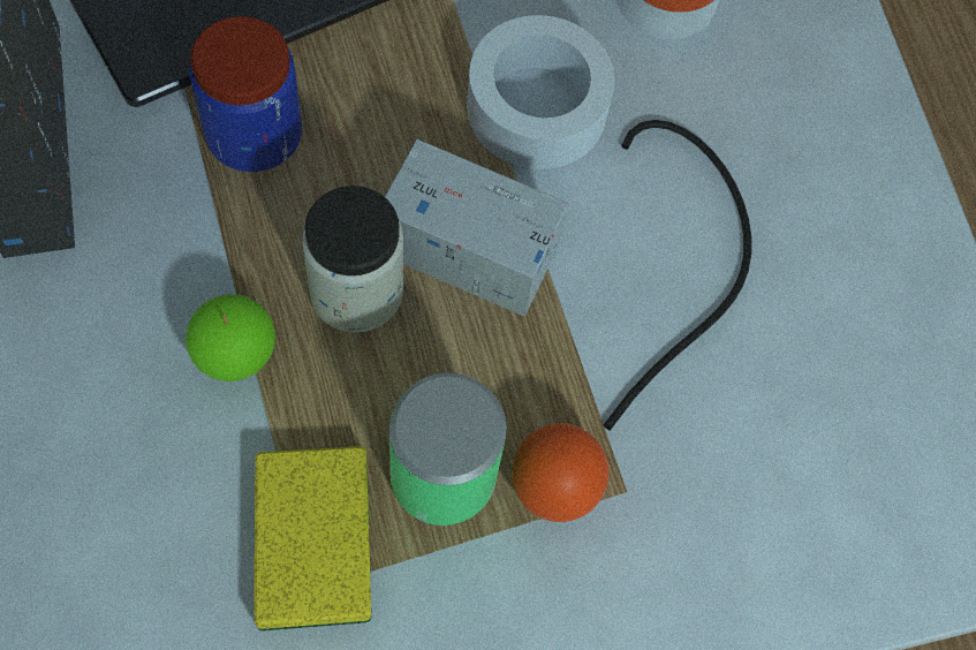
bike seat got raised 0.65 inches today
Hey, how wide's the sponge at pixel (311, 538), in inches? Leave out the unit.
3
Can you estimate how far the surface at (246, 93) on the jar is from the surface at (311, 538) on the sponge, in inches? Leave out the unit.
12
